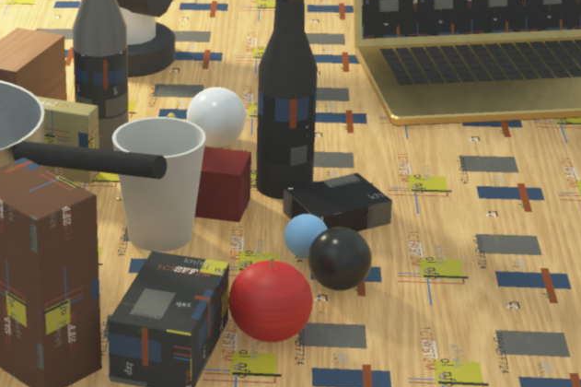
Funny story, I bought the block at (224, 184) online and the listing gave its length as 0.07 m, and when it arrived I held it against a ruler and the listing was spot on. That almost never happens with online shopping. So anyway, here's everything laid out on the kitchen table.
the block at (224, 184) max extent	0.07 m
